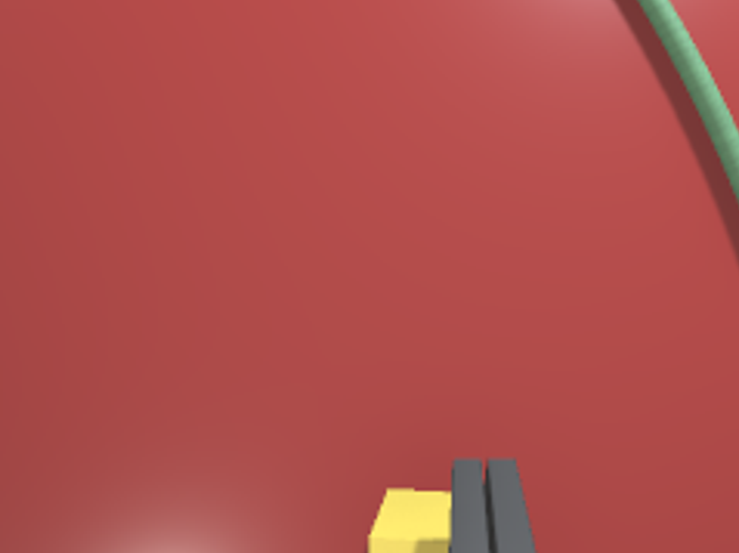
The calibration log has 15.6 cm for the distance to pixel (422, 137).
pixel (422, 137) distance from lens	15.6 cm
